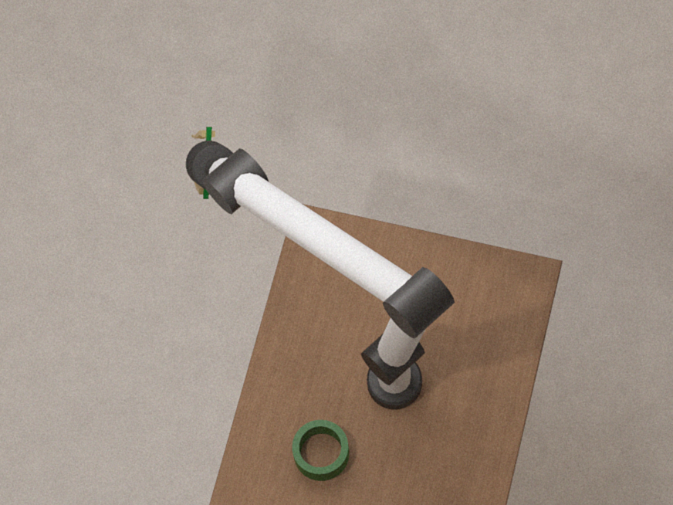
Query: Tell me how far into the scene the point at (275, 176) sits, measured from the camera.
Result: roughly 4.68 m
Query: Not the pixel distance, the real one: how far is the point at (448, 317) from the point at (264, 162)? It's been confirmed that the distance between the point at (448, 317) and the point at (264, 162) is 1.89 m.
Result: 1.89 m
